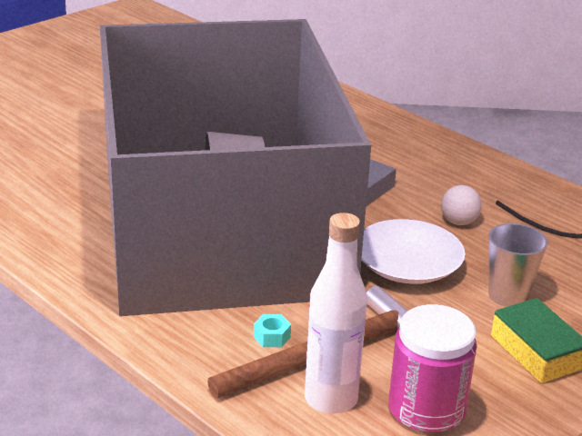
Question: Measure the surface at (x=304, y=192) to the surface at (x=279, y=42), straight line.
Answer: around 0.395 meters

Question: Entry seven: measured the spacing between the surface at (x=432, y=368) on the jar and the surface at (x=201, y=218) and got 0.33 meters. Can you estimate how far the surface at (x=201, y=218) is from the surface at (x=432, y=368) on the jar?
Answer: 0.33 meters

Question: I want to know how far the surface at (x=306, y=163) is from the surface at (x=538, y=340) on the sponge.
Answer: around 0.335 meters

